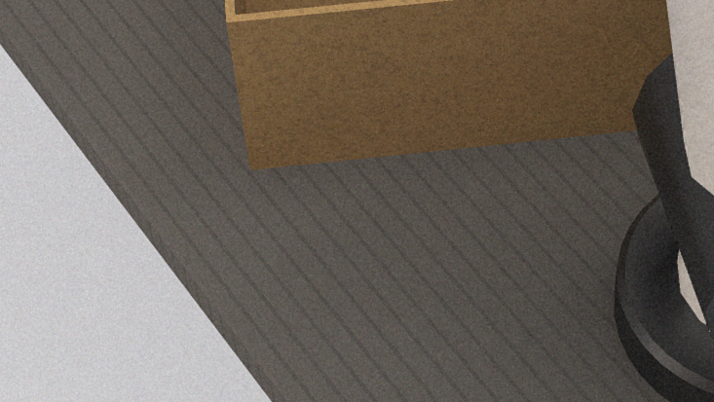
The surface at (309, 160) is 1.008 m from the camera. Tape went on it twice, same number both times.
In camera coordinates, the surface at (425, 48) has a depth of 0.945 m.
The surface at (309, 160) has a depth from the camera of 1.008 m.
